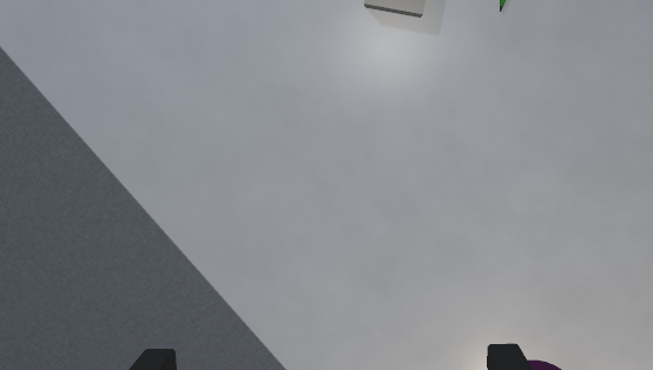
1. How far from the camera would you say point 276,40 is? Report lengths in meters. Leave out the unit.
0.43
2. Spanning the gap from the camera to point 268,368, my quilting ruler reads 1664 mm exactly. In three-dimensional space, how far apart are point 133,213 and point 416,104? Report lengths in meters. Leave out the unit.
1.313
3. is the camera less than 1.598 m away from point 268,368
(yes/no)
no
